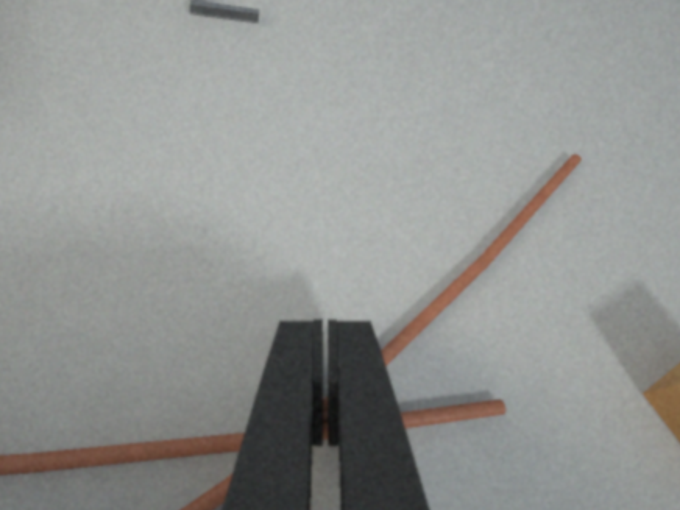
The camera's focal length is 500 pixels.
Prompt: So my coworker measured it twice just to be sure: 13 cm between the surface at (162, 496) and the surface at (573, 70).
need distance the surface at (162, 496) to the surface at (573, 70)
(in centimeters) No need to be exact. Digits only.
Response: 13

